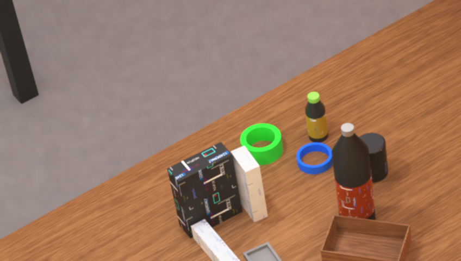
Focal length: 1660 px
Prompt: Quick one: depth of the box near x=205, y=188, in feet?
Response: 13.2 feet.

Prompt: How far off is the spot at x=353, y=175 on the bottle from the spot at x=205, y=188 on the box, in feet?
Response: 1.2 feet.

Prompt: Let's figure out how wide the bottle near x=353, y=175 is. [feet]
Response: 0.3 feet.

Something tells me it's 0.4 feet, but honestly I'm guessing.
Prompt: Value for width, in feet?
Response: 0.3 feet.

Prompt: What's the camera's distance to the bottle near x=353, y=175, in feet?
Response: 12.8 feet.

